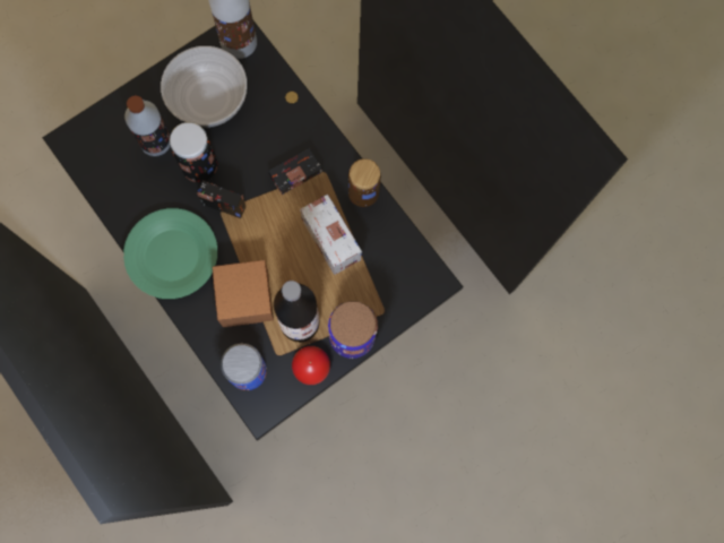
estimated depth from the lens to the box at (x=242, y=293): 1.69 m.
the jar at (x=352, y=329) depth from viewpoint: 1.62 m.
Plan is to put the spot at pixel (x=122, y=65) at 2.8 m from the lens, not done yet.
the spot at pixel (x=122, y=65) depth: 2.91 m.
